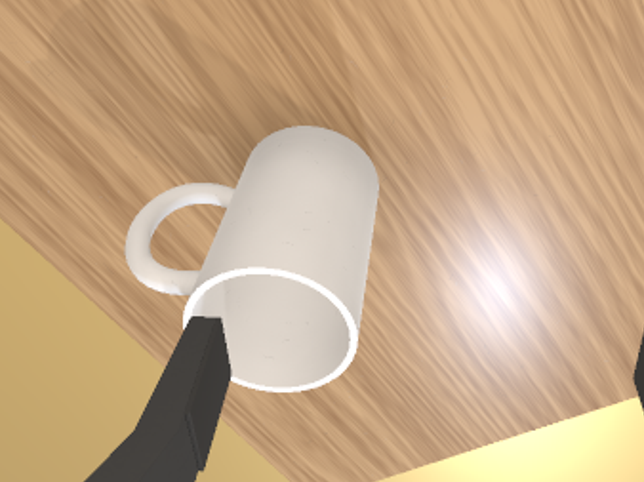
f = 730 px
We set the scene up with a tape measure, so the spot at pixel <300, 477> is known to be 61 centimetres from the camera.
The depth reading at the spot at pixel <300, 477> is 61 centimetres.
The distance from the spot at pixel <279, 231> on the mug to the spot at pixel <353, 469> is 33 centimetres.
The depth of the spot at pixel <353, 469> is 60 centimetres.
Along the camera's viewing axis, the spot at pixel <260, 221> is 34 centimetres out.
